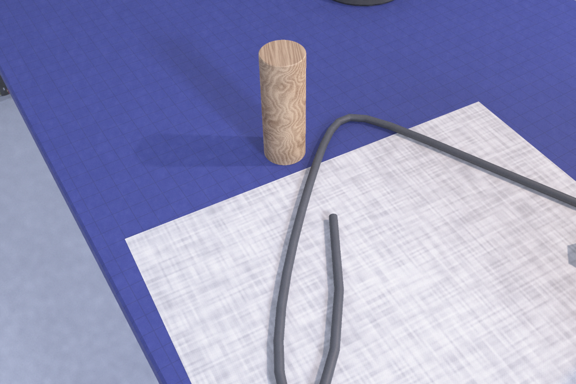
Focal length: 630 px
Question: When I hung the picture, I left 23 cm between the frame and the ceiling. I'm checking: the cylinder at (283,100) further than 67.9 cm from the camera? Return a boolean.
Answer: false

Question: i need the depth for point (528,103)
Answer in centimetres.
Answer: 52.2

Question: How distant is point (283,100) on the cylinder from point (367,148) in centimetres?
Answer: 9

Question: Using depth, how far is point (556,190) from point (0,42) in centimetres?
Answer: 51

